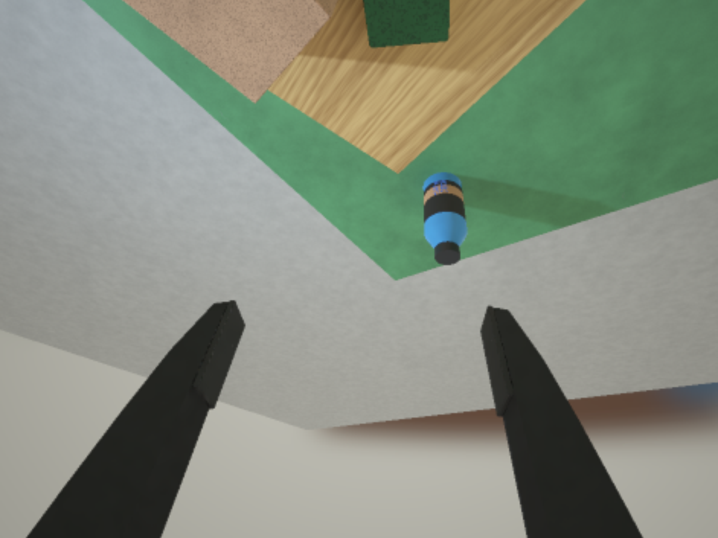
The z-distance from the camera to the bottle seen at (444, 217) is 0.43 m.
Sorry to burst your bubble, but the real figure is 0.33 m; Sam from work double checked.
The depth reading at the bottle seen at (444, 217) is 0.33 m.
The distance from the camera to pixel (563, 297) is 1.81 m.
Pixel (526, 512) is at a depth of 0.07 m.
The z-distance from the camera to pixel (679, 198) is 1.21 m.
